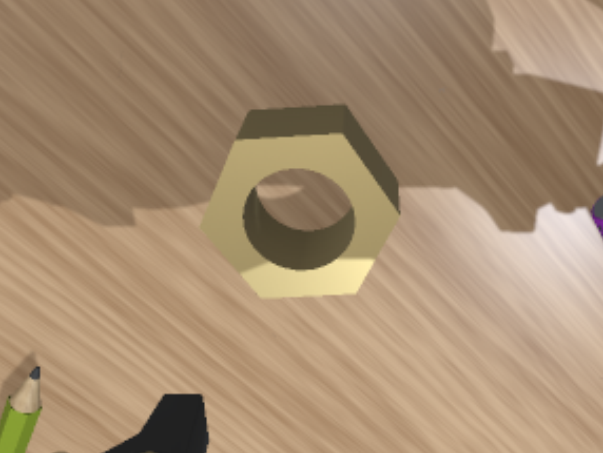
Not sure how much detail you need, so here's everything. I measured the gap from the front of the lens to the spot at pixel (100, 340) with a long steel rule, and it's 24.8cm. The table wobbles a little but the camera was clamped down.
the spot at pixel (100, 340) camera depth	24.8cm
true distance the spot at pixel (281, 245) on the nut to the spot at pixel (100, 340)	7.9cm
